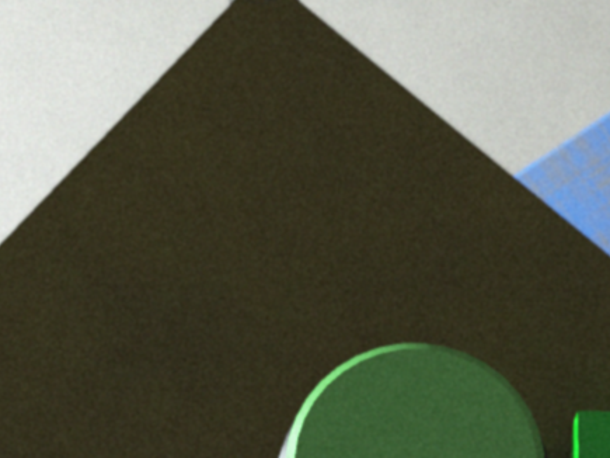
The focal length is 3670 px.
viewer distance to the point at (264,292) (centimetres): 98
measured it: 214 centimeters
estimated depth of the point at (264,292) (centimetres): 214
